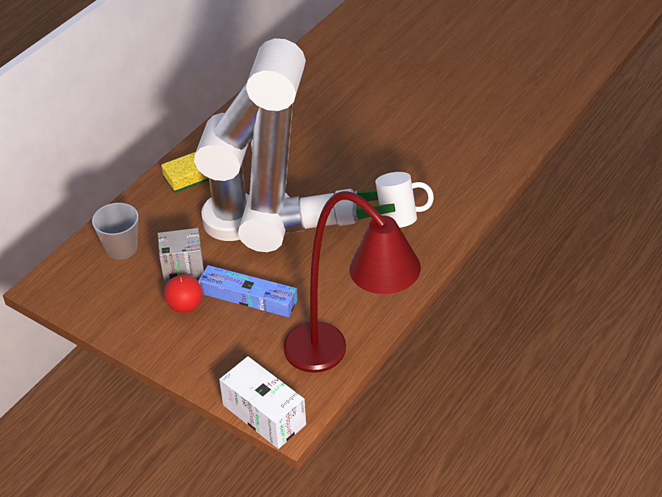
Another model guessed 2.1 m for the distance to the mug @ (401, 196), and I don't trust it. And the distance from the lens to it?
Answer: 2.13 m
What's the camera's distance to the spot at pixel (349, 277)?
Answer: 2.17 m
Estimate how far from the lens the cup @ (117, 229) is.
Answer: 2.25 m
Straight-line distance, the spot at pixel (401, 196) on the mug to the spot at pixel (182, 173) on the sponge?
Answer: 0.48 m
